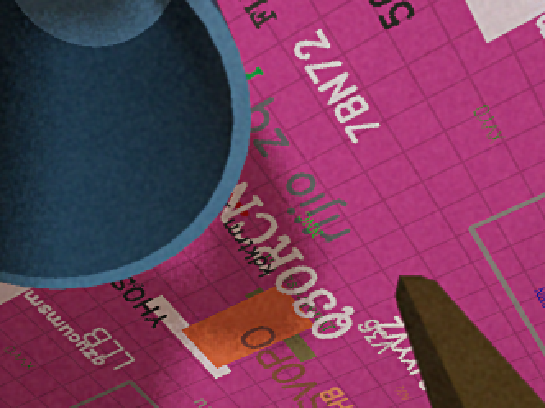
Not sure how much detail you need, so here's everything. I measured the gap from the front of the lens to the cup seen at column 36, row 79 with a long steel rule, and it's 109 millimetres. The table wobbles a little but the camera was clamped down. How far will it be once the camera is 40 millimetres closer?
Going by the figure you gave, it's 69 millimetres.
